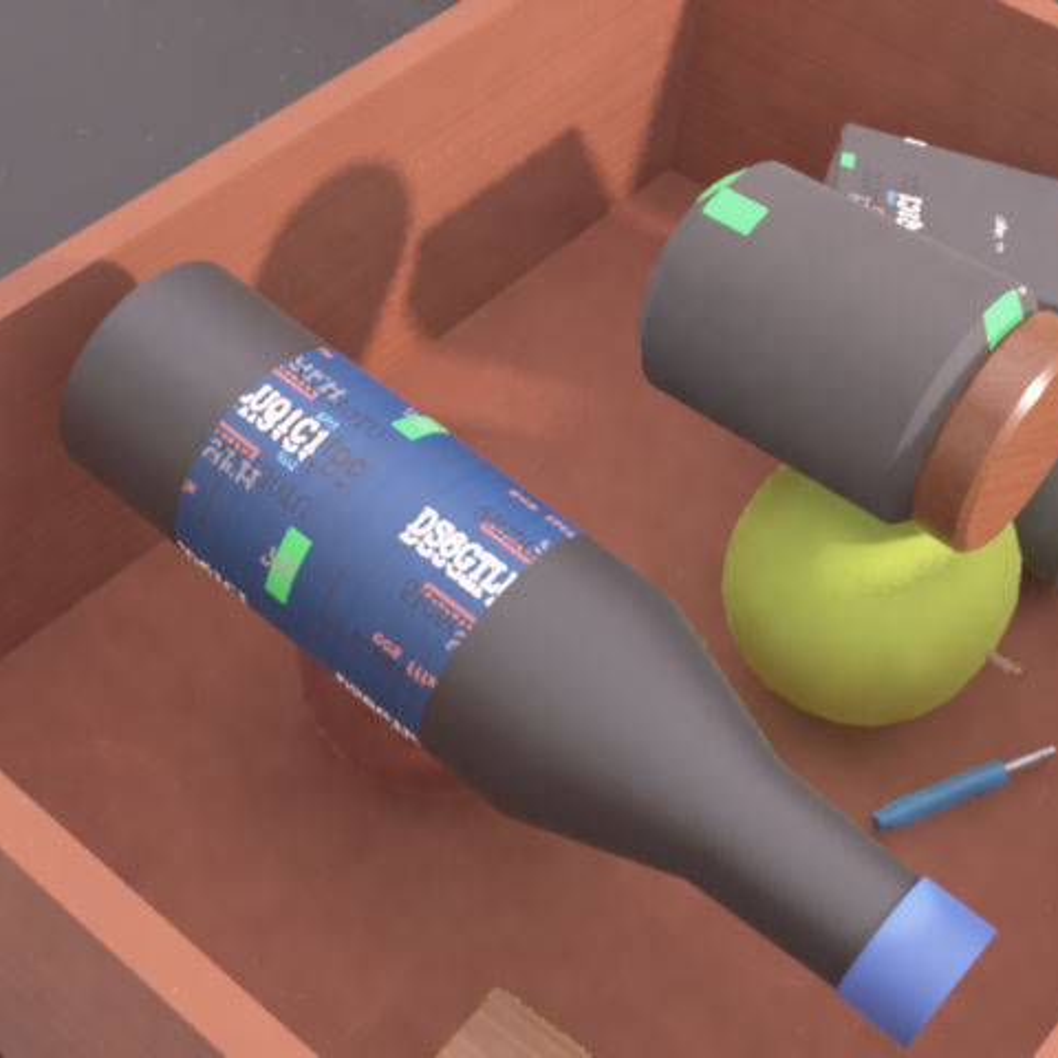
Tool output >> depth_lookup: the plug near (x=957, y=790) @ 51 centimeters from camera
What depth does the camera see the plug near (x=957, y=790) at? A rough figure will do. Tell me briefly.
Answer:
51 centimeters from the camera.
